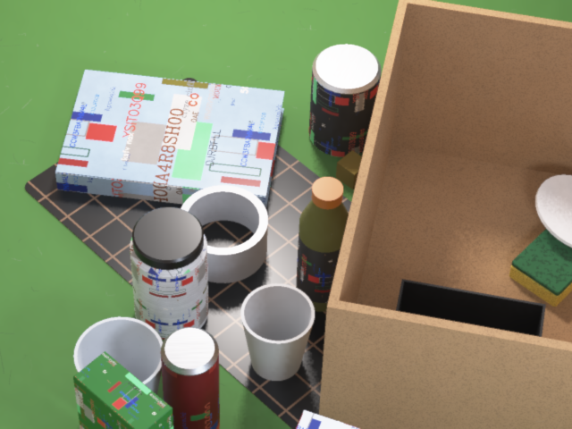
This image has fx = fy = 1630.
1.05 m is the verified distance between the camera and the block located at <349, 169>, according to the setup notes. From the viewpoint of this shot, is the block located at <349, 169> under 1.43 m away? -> Yep.
